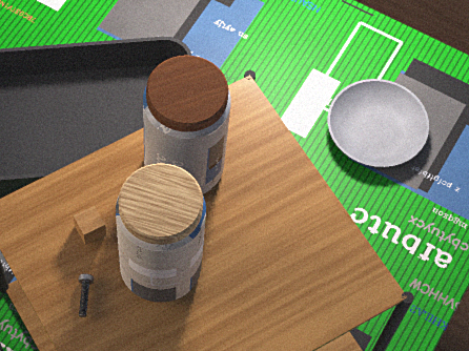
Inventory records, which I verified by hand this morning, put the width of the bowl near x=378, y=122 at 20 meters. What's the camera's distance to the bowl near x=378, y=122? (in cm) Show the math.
20 meters can't be right, so I'll go by the picture.
Physical size: about 12.5 cm
Edge pixels: (328, 122), (428, 122)
Apparent size = 428 - 328 = 100 px
Focal length: about 1130 px
Depth = focal length * physical size / apparent size = 1130 * 12.5 / 100 = 141.2 cm
